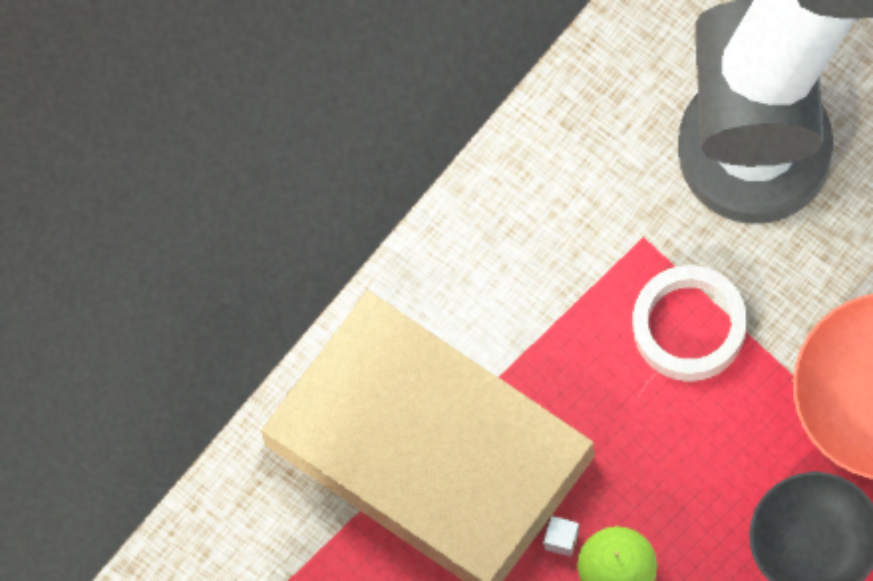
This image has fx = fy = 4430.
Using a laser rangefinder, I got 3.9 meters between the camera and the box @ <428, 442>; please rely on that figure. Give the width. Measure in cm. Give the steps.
Depth = 390.0 cm (from the question)
Opposite edges: (374, 520), (479, 367)
Apparent size = sqrt((479 - 374)^2 + (520 - 367)^2) = 186 px
Actual size = depth * apparent size / focal length = 390.0 * 186 / 4430 = 16.4 cm
